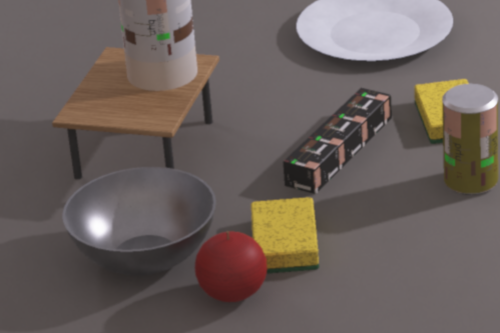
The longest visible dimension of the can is 13 centimeters.
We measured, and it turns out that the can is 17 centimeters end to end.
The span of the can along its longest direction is 17 centimeters.
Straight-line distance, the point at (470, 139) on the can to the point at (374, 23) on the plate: 60 centimeters.
